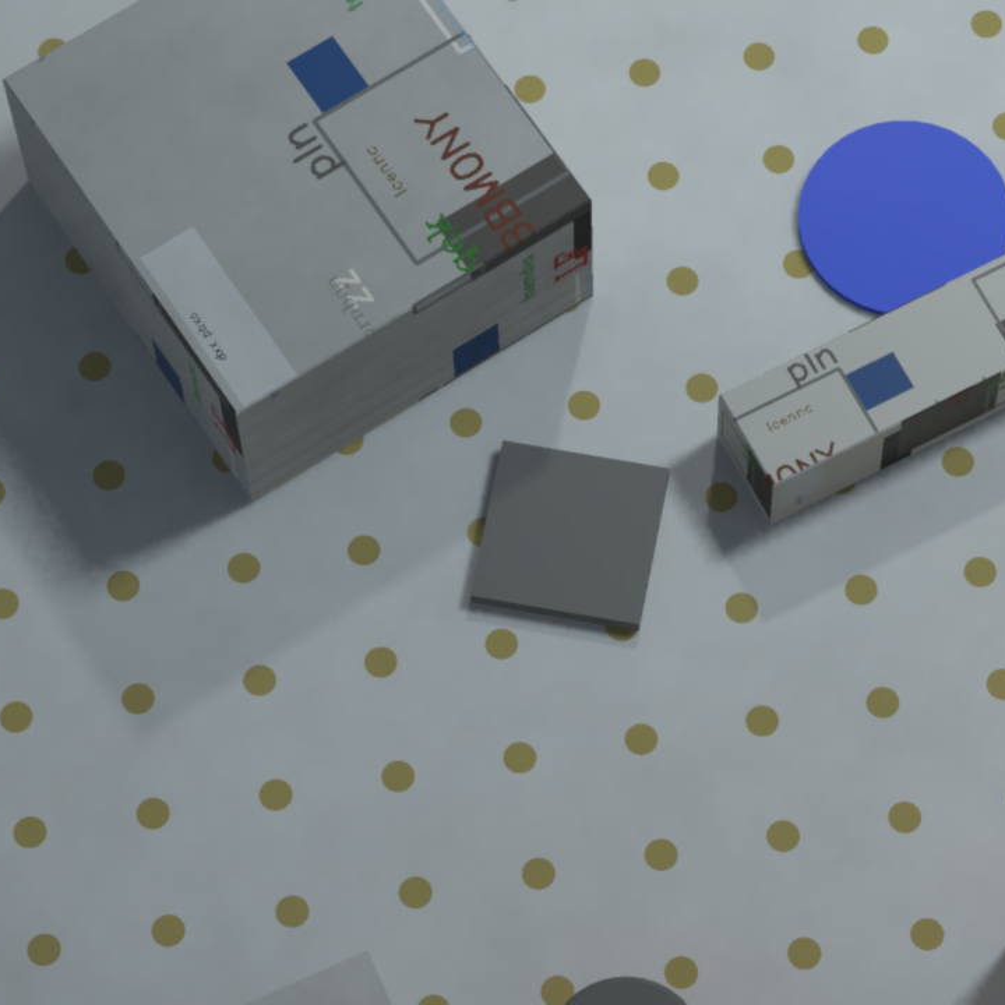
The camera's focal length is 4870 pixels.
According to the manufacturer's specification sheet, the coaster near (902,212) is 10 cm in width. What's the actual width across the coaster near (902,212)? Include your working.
Physical size = 10.0 cm (as stated)
Answer: 10.0 cm
